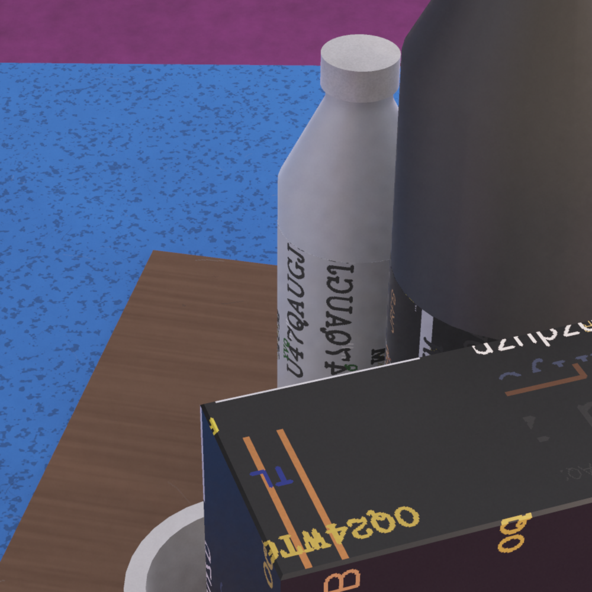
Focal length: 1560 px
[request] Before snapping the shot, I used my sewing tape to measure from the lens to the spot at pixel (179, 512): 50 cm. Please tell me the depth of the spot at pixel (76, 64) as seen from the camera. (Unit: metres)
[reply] ~0.833 m.
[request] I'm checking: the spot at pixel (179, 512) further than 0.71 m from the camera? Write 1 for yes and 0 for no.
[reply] 0
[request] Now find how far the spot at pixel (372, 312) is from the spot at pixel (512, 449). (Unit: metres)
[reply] ~0.223 m.
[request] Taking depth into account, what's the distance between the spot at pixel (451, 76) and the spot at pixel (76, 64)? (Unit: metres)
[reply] ~0.472 m.
